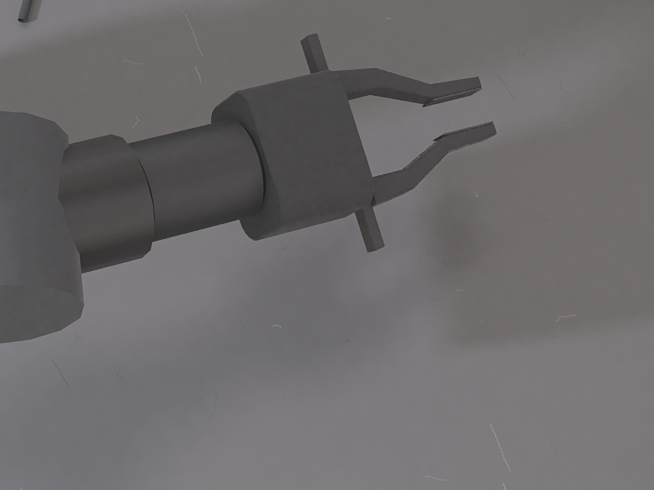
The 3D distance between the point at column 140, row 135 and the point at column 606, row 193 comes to 10.2 inches.
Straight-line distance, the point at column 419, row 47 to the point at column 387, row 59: 0.8 inches.
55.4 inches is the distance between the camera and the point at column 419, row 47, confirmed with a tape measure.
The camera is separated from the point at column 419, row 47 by 55.4 inches.
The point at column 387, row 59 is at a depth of 55.3 inches.
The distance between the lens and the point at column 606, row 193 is 54 inches.
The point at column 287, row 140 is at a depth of 48 inches.
